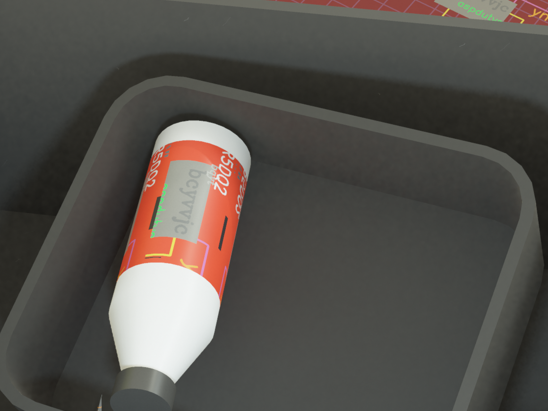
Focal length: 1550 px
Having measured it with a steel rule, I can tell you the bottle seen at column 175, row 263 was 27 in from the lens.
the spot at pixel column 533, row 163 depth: 32 in.
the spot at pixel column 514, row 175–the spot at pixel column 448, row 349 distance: 4 in.
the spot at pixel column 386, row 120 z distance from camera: 31 in.
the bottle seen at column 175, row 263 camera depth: 27 in.
